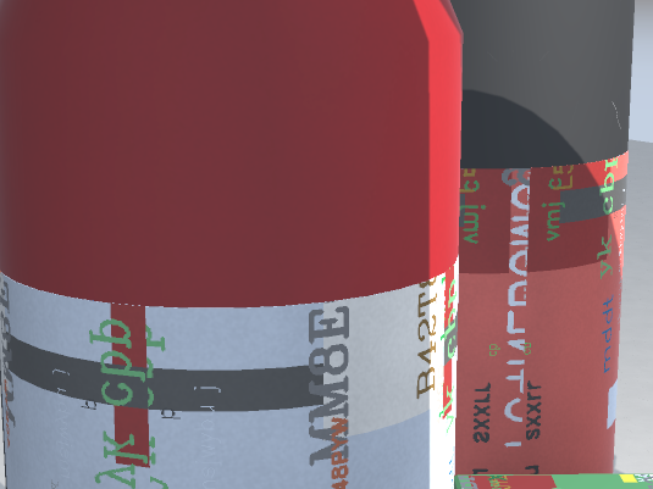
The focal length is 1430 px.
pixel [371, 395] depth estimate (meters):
0.212
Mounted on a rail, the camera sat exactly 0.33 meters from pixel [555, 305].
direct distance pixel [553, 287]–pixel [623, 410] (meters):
2.594
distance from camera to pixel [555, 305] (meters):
0.33
